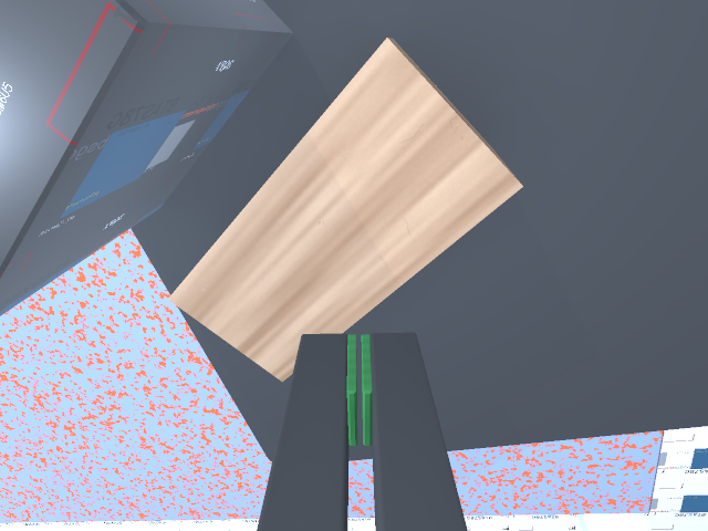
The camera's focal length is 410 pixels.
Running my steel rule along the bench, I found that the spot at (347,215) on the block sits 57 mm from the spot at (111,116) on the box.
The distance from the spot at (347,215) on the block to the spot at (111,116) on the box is 57 mm.
